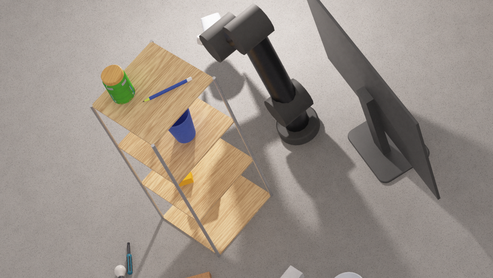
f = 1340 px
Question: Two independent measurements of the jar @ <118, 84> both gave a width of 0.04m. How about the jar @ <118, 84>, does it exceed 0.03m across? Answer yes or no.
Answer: Yes.

